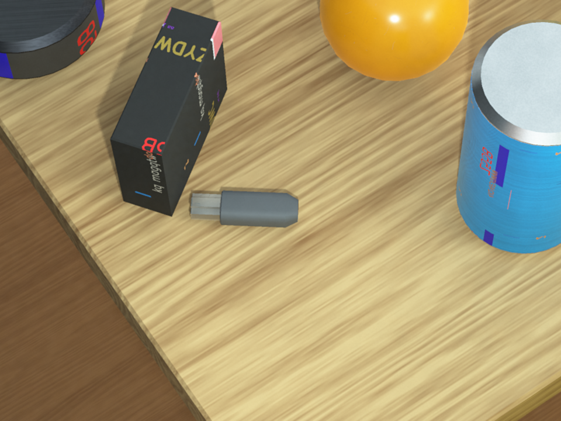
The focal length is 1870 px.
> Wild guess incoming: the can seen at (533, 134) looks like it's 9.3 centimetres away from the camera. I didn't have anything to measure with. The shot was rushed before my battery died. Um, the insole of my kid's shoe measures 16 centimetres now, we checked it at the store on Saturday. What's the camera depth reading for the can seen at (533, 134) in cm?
83.2
